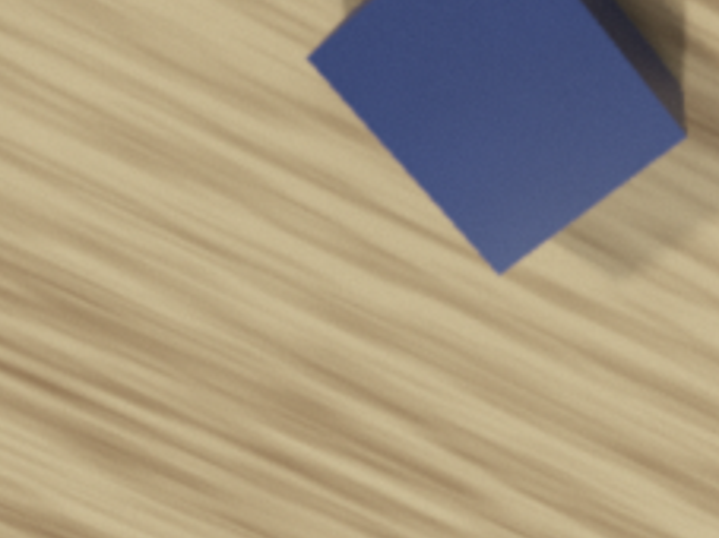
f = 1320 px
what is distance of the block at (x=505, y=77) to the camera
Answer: 26.1cm.
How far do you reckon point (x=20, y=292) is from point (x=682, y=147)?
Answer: 16.7cm.
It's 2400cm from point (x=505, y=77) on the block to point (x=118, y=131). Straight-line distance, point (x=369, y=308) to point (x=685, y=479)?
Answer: 9.3cm.
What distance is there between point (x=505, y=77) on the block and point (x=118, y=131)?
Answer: Roughly 10.4cm. The 2400cm figure must have the wrong number or unit.
